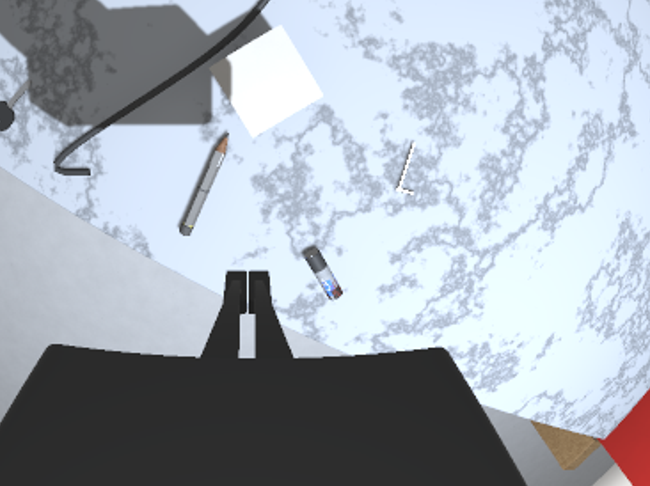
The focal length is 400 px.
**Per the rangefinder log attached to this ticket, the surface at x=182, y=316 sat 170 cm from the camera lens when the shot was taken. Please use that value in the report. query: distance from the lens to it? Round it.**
170 cm

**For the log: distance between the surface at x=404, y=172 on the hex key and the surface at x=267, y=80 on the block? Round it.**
roughly 20 cm

